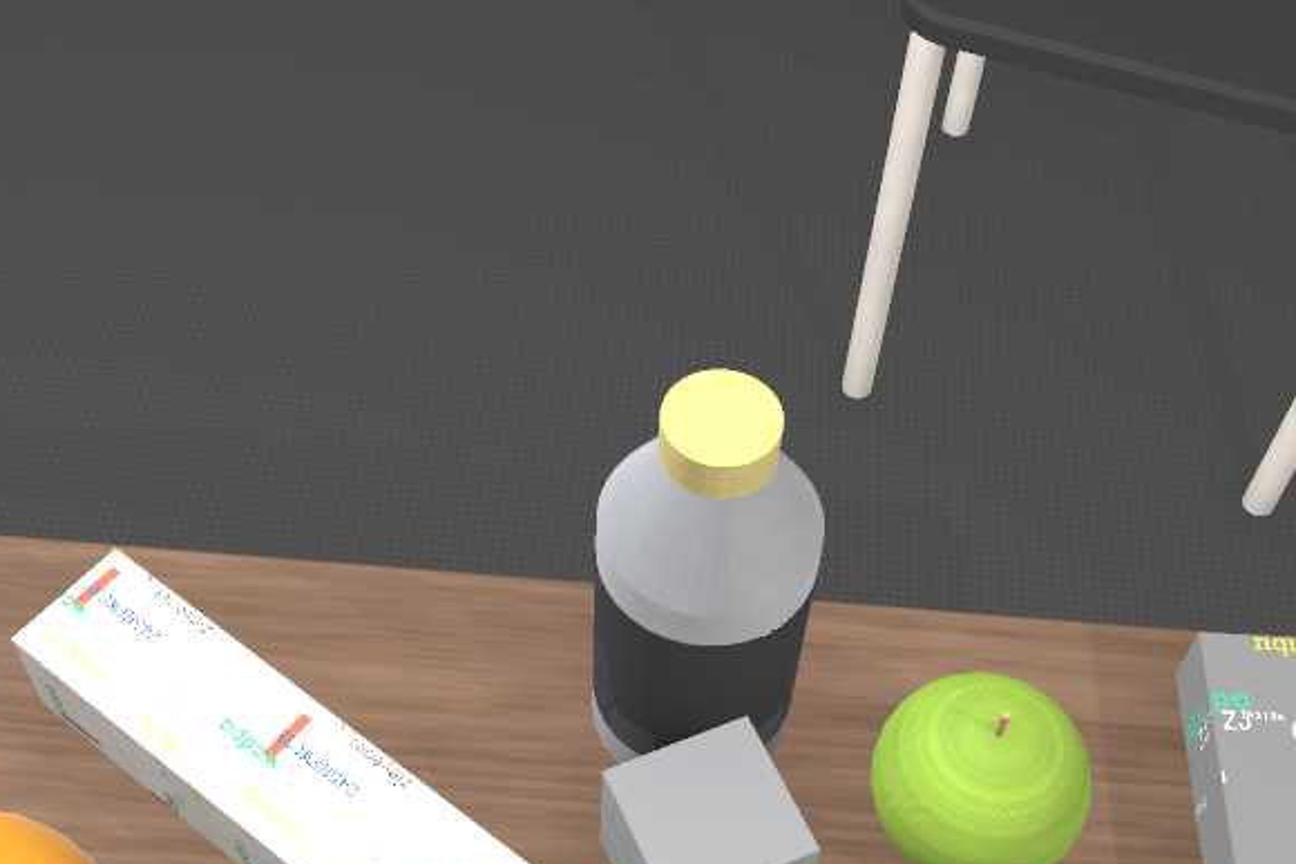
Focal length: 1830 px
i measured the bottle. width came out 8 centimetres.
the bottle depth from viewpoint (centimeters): 64
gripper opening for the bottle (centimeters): 8
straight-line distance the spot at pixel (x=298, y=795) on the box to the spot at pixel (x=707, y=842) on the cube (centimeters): 16
